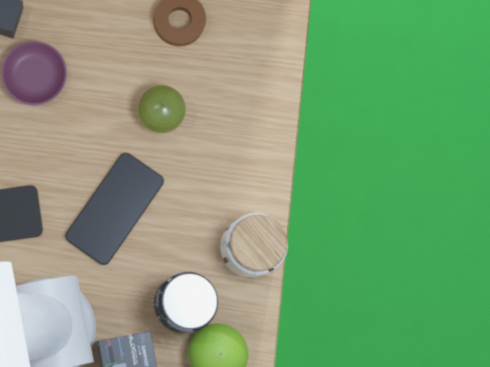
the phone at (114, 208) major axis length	0.15 metres
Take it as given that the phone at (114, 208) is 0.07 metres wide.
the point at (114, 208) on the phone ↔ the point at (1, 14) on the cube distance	0.31 metres
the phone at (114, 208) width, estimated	0.07 metres
